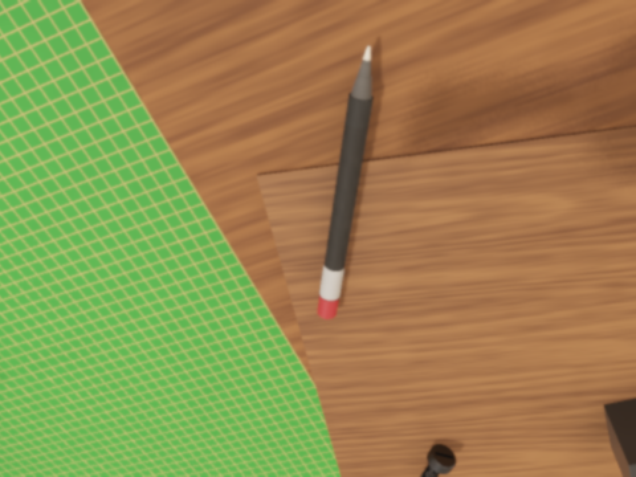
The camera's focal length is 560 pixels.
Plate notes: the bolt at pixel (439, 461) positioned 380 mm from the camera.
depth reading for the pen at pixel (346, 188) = 275 mm
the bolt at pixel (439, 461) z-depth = 380 mm
